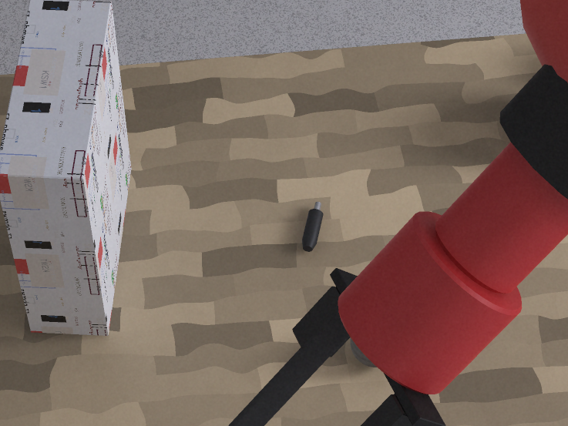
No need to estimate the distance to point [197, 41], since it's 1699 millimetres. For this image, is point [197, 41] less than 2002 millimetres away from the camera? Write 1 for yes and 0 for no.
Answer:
1
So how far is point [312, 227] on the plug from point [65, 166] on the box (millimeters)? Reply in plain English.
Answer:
I get 199 millimetres.
